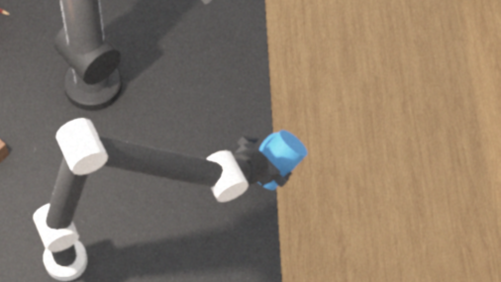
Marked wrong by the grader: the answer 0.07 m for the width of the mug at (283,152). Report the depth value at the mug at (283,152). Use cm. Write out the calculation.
Real span ~ 8.7 cm
Edge pixels: (270, 134), (297, 164)
Apparent span = sqrt((297 - 270)**2 + (164 - 134)**2) = 40 px
Focal length ~ 990 px
Distance = focal length * real span / apparent span = 990 * 8.7 / 40 = 215.3 cm
